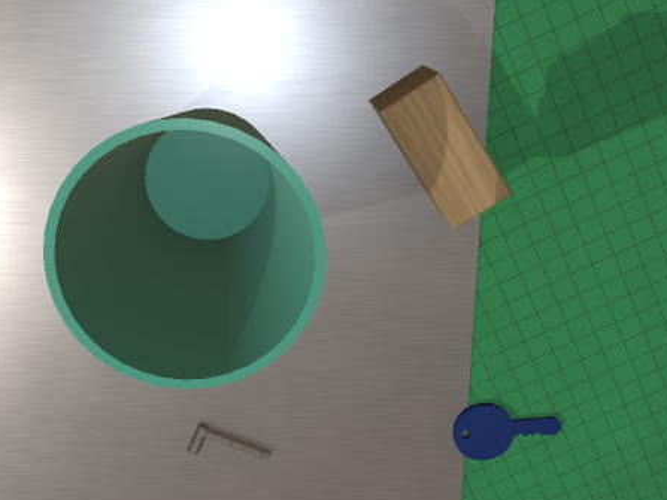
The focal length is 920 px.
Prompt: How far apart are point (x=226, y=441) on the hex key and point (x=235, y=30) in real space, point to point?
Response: Around 16.9 centimeters, point to point.

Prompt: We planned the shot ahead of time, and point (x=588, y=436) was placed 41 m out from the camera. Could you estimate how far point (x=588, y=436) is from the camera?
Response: About 40.9 centimeters, going by the photo. Is 41 m a typo?

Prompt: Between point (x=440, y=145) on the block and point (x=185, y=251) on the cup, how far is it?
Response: The distance is about 10.3 centimeters.

